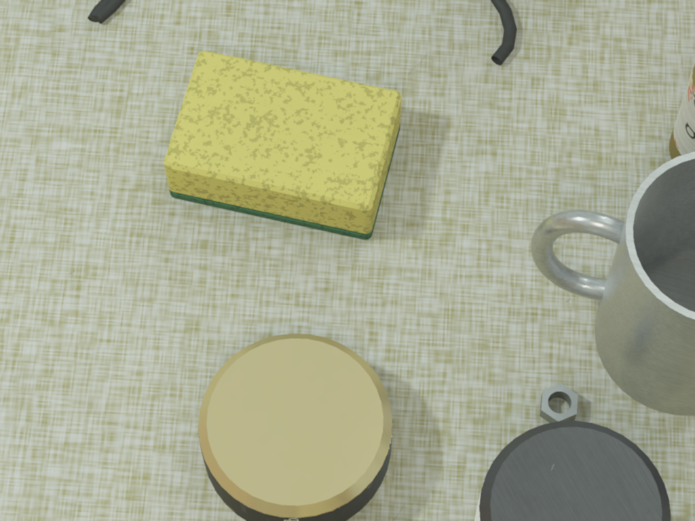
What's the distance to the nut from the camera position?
Approx. 840 mm.
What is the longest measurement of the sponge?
Approx. 102 mm.
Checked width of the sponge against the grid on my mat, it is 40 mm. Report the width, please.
40 mm.
